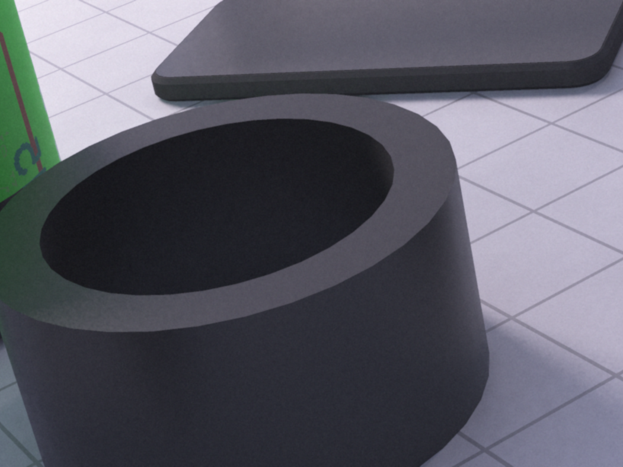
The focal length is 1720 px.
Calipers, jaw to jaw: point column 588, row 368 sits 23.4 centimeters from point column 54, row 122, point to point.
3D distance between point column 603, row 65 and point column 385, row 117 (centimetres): 12.8
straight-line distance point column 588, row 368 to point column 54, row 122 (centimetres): 23.4
